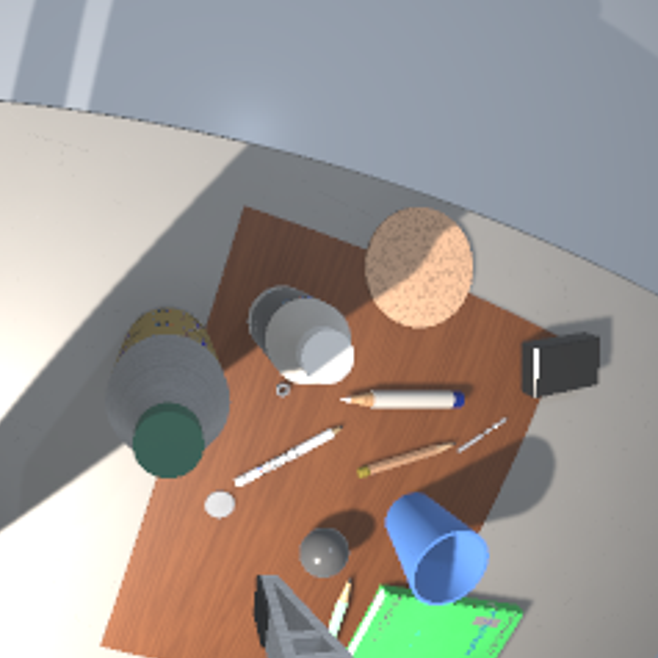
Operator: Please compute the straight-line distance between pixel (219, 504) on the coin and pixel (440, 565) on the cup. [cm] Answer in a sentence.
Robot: It's about 20 cm.
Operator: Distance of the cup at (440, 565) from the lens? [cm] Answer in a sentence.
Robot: It's roughly 46.3 cm from the lens.
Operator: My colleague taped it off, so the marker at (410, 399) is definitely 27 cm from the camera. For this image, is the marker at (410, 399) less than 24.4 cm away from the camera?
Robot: no
